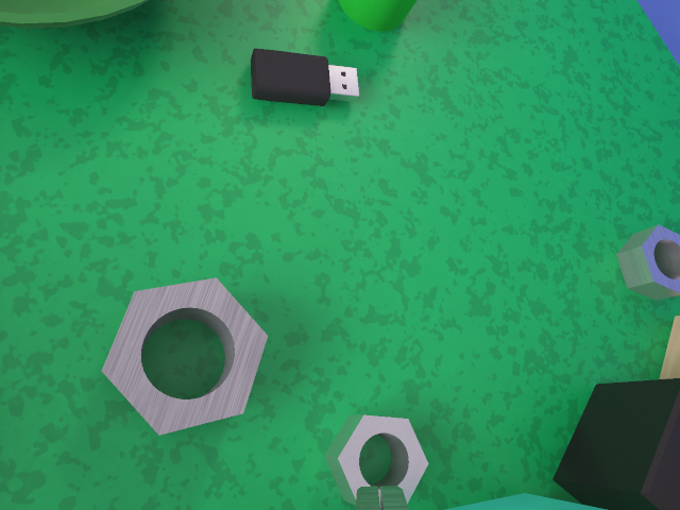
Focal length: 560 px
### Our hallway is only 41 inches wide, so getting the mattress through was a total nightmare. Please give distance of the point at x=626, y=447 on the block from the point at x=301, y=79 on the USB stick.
~6.5 inches

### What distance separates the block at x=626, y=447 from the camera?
Close to 7.1 inches.

